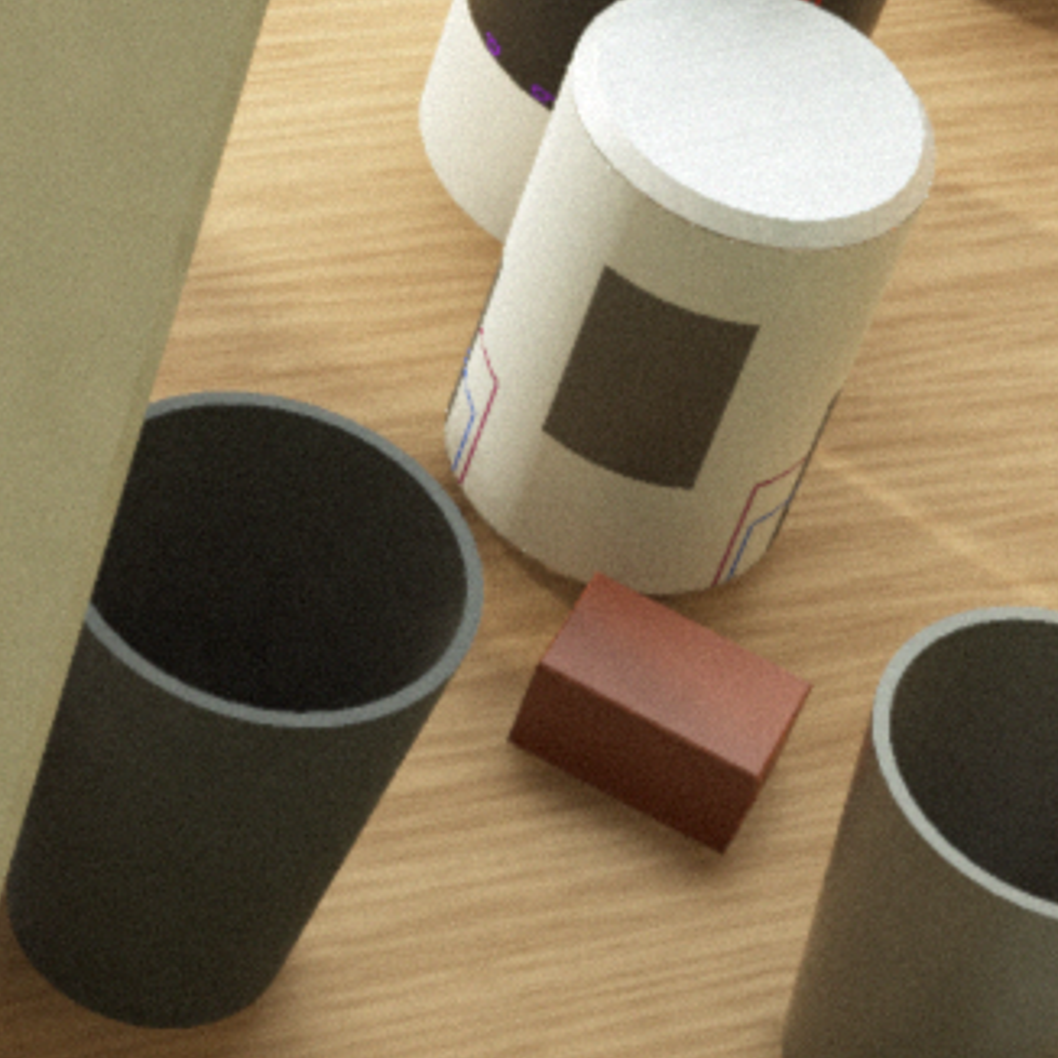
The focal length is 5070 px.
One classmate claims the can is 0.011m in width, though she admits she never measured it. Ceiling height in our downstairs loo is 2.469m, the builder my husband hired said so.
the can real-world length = 0.125m
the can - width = 0.072m
